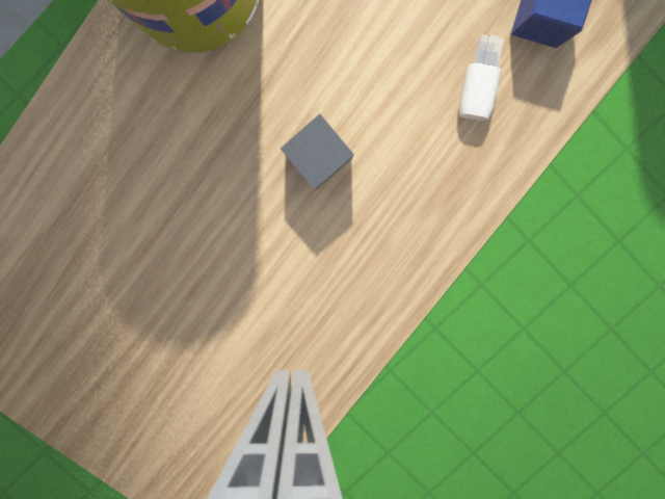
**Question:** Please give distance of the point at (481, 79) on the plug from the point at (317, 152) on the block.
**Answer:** 9.4 cm

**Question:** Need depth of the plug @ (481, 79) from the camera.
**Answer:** 22.1 cm

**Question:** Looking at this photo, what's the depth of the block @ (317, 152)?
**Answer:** 21.1 cm

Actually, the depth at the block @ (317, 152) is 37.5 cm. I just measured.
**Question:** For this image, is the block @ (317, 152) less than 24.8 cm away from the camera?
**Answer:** No

